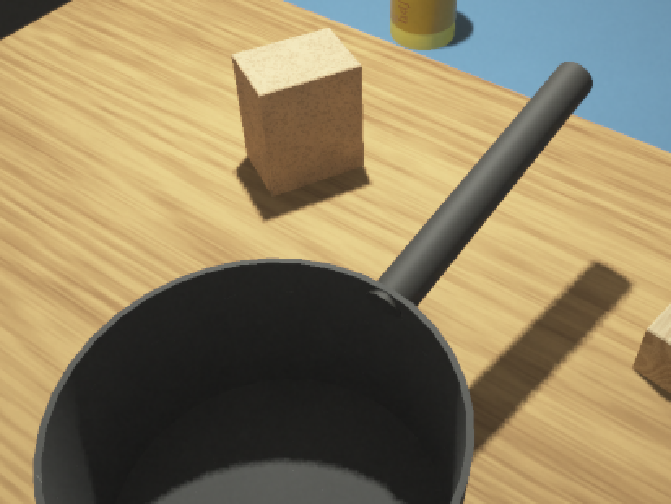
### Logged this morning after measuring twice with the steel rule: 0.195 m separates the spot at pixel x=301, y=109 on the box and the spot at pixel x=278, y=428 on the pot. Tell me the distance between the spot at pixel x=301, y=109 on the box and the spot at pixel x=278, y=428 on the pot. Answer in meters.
0.195 m.

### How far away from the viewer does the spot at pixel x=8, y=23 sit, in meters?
~2.382 m.

